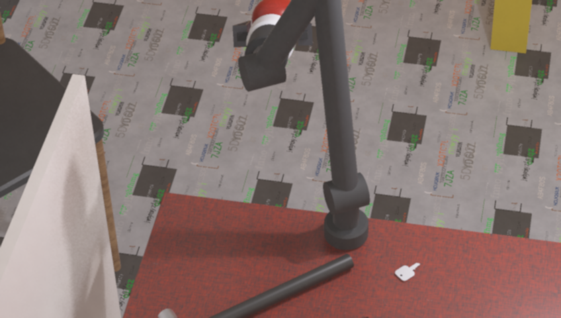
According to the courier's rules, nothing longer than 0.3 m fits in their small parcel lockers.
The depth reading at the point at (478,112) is 4.2 m.
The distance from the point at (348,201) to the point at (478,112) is 1.67 m.
